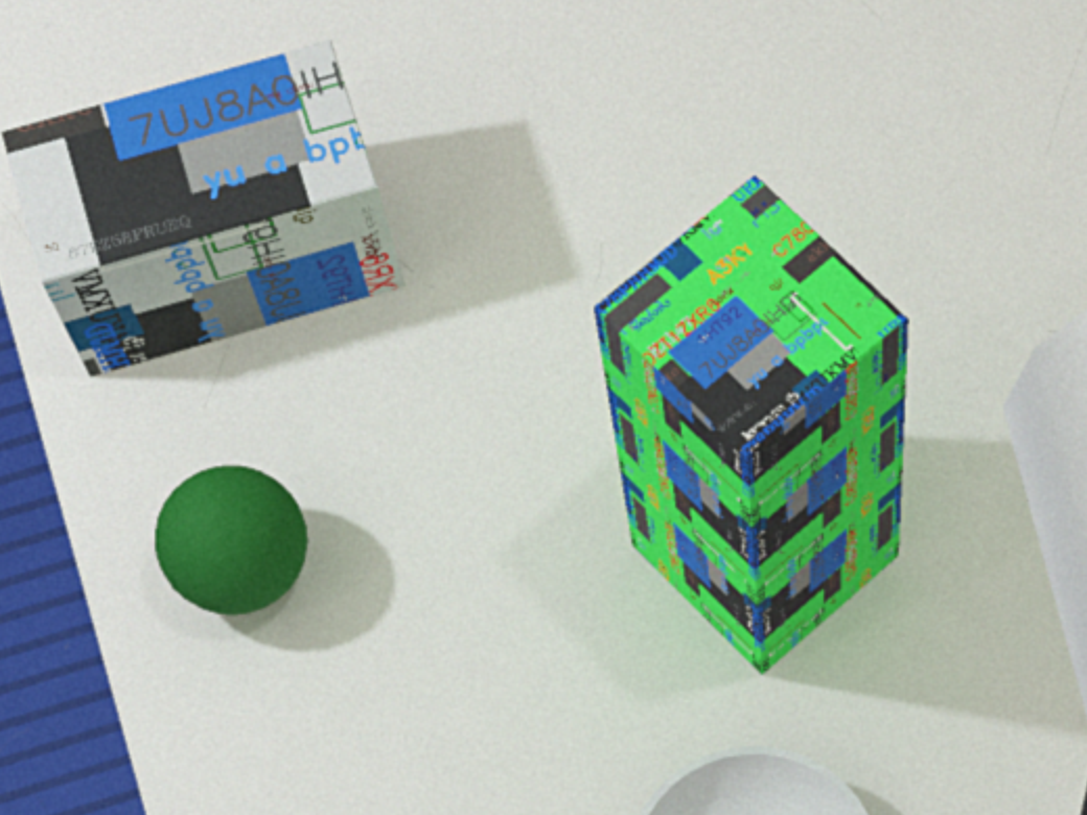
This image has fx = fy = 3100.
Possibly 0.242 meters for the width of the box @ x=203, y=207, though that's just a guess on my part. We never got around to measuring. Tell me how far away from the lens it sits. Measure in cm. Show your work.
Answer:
True size ~ 12.5 cm
Opposite edges: (36, 257), (368, 162)
Apparent size = sqrt((368 - 36)**2 + (257 - 162)**2) = 345 px
Depth = focal length * true size / apparent size = 3100 * 12.5 / 345 = 112.3 cm
